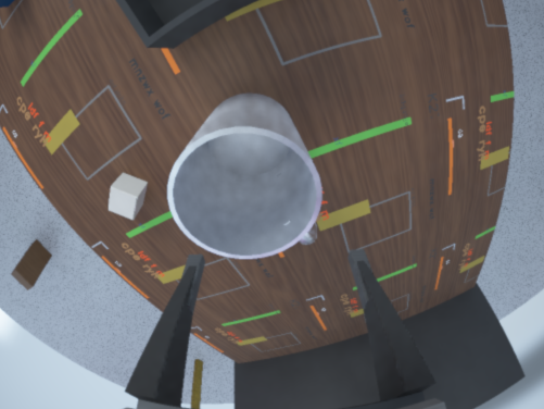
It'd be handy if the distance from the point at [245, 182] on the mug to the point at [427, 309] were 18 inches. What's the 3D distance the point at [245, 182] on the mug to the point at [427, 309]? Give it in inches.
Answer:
Around 20 inches.
